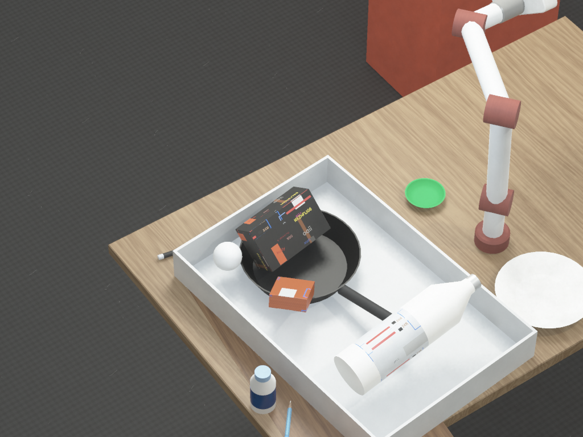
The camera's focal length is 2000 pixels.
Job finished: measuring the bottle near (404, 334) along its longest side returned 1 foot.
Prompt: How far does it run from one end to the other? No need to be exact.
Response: 1 foot

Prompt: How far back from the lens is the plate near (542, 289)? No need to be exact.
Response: about 12 feet

